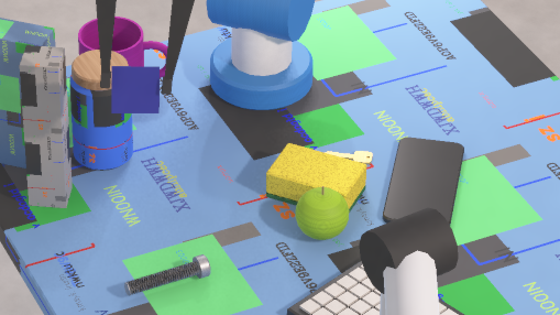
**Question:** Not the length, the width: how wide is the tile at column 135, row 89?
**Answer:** 5 cm

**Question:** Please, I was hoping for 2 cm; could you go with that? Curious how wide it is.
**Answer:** 5 cm

